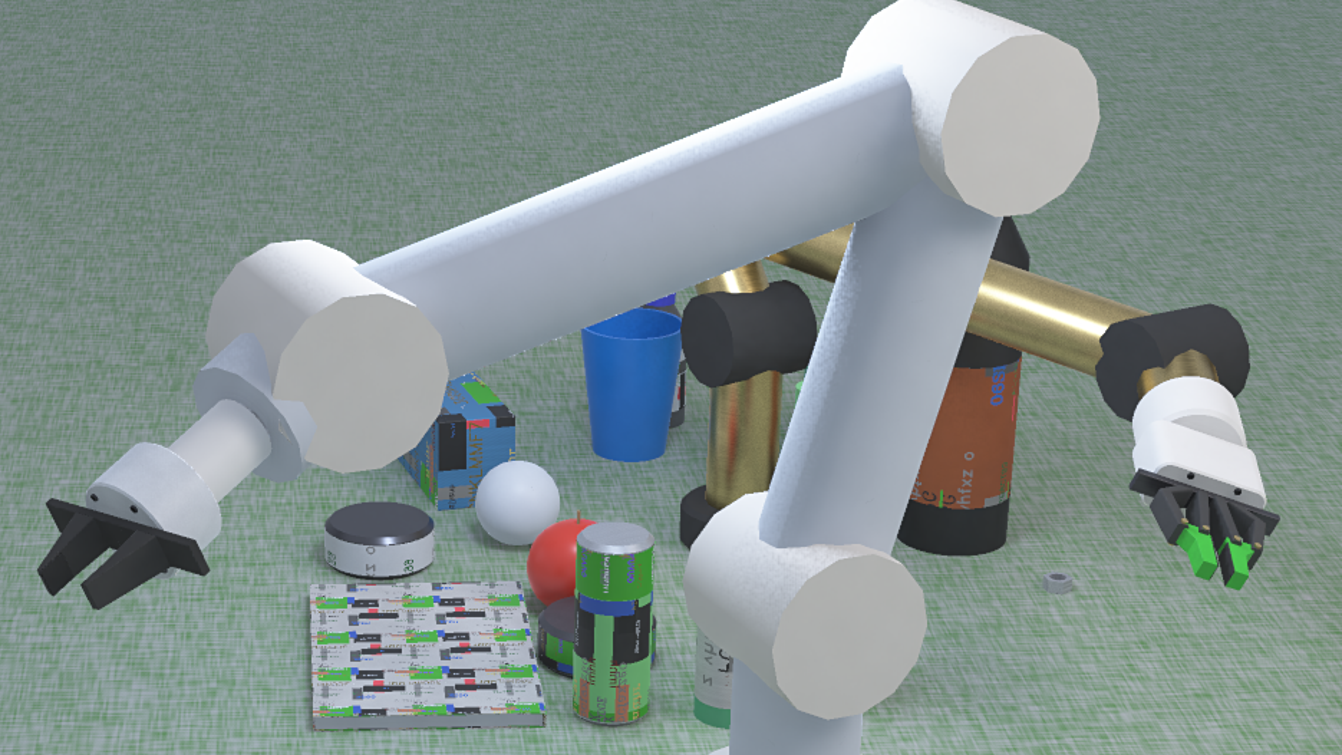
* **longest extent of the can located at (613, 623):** 14 centimeters
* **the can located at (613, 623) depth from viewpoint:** 203 centimeters
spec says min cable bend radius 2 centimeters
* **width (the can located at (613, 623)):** 5 centimeters
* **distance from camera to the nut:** 229 centimeters
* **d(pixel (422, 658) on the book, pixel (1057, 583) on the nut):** 50 centimeters
